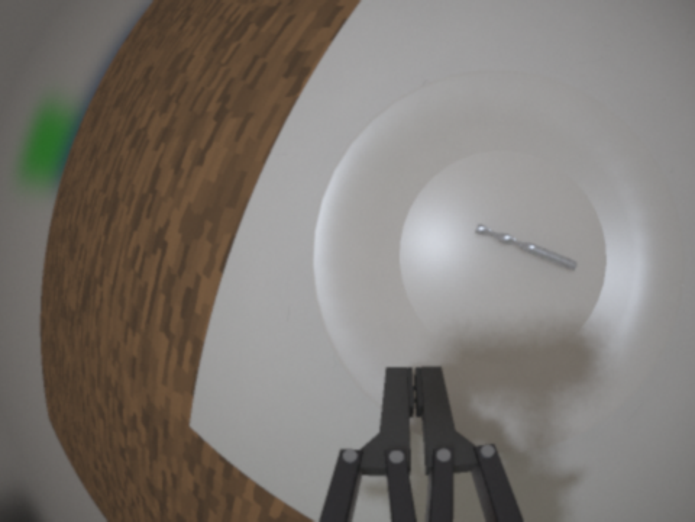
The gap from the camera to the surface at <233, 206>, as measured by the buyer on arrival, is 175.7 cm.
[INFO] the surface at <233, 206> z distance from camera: 175.7 cm
